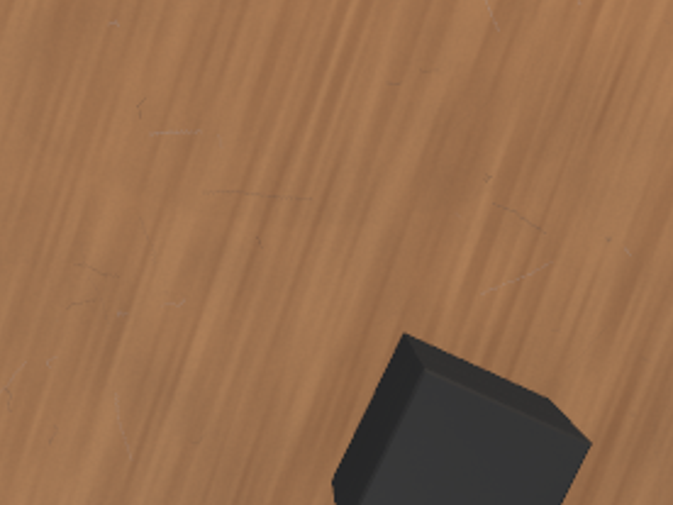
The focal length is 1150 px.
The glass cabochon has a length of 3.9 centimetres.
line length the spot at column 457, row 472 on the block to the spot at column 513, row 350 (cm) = 4
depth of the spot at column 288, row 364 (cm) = 25
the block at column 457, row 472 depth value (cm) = 22
